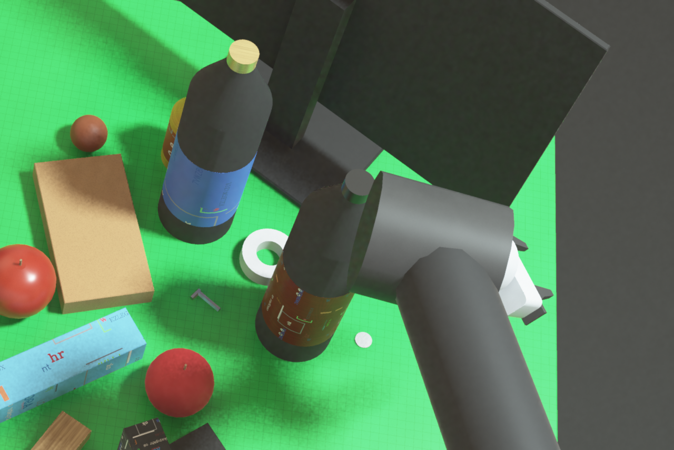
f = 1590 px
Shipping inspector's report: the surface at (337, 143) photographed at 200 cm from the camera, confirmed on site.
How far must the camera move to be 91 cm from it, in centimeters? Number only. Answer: 109
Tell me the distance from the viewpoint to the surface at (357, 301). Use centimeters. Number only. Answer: 190
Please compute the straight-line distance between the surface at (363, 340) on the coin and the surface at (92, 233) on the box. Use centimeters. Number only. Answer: 34
